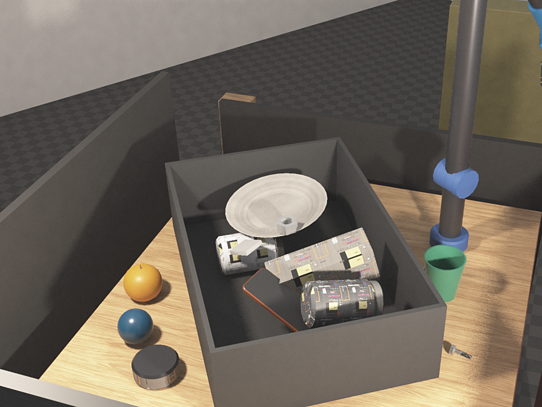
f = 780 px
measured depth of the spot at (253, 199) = 1.7 m
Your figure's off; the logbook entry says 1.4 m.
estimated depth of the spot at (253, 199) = 1.4 m
